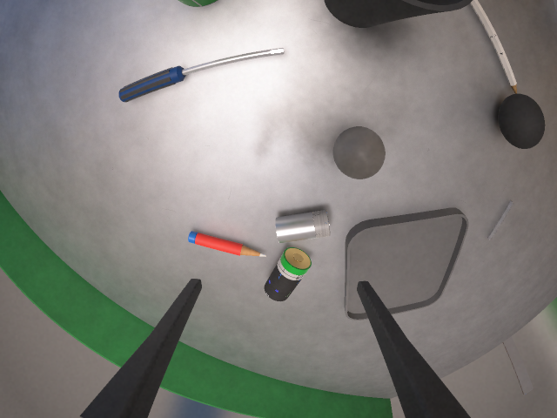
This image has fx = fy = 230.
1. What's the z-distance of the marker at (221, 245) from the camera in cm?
approx. 24.6 centimeters
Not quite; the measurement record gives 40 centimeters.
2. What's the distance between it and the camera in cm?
40 centimeters
